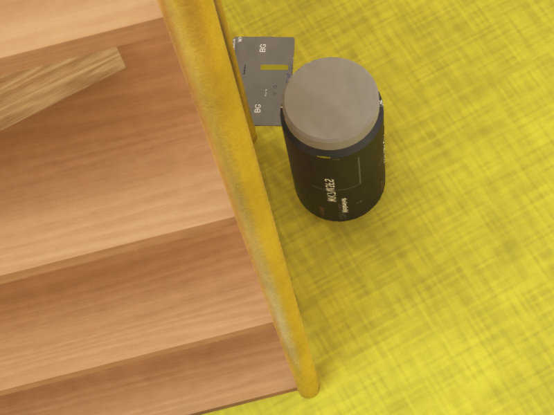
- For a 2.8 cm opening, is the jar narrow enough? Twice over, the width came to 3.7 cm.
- no
